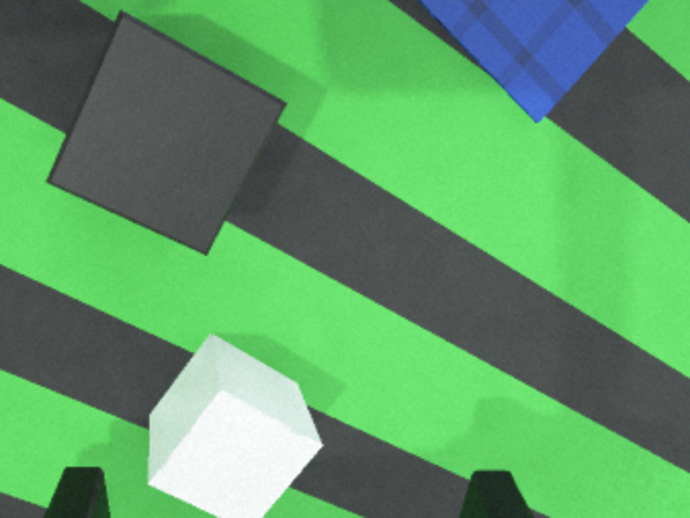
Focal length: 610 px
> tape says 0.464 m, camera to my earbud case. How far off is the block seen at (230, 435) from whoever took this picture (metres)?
0.122
